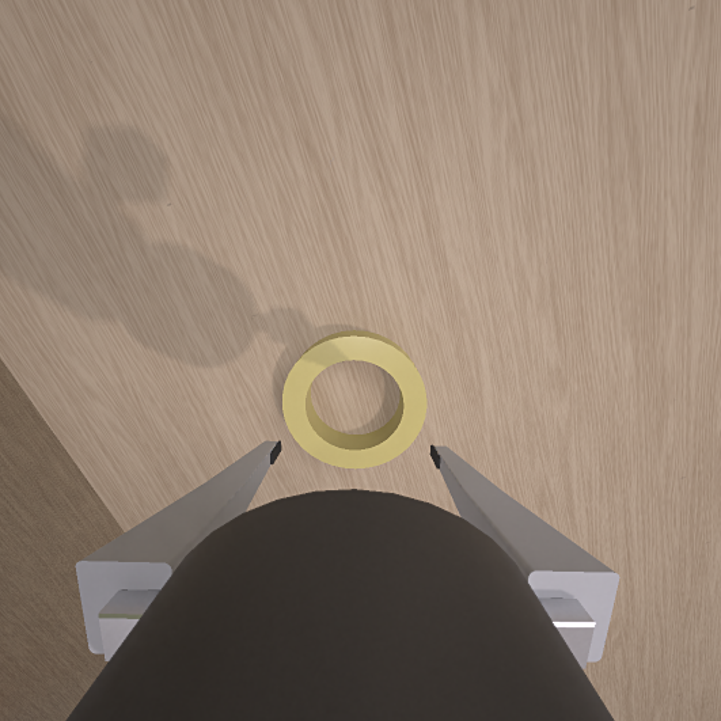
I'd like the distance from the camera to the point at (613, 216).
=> 203 millimetres
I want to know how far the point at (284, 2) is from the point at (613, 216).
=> 251 millimetres
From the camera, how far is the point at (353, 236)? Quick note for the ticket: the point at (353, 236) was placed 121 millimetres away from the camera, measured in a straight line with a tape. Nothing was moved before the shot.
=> 121 millimetres
